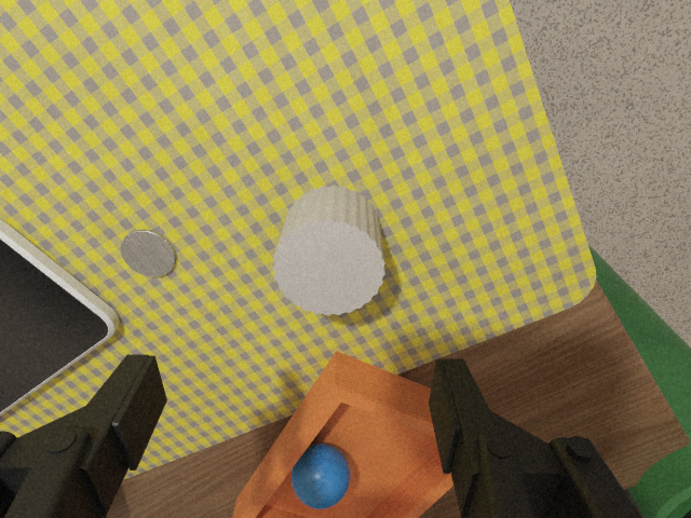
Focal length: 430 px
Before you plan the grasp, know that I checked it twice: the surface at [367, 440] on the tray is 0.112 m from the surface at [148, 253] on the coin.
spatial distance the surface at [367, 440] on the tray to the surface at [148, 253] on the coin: 0.112 m
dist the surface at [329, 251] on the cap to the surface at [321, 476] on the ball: 0.097 m
